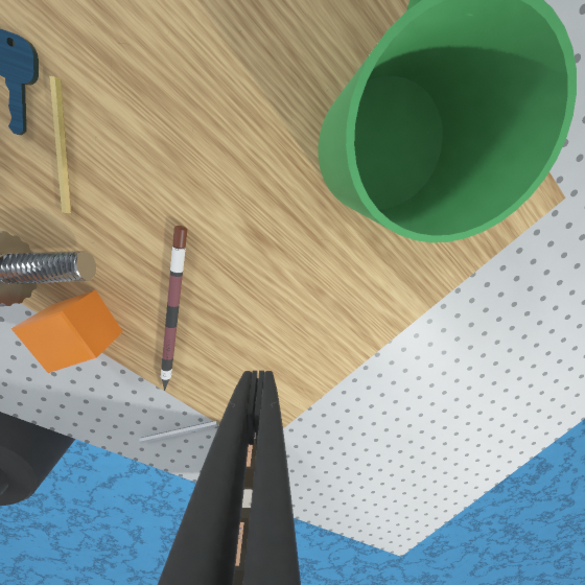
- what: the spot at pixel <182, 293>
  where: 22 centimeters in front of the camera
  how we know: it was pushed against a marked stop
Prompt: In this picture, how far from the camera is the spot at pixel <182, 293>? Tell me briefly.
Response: Depth: 22 centimeters.

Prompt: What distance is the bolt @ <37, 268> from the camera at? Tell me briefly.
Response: That's 17.6 centimeters.

